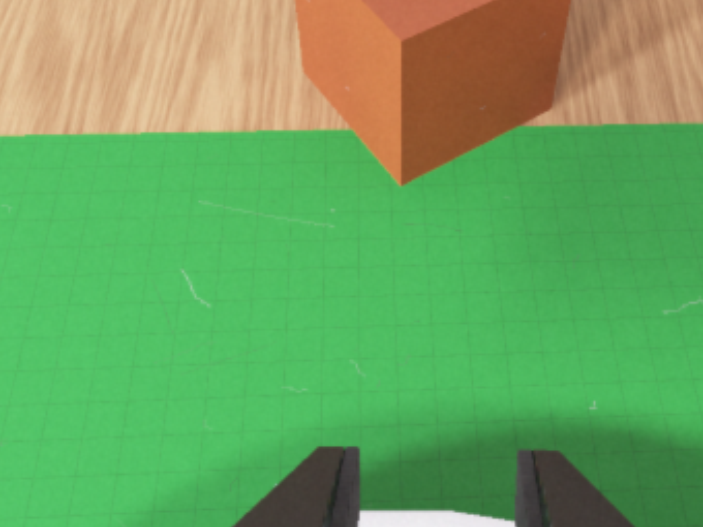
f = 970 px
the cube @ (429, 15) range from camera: 21.7 cm
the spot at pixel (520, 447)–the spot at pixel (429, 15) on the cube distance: 9.9 cm
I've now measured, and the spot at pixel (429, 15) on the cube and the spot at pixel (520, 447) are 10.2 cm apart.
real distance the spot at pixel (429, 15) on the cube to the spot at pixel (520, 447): 10.2 cm
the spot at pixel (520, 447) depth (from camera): 21.8 cm
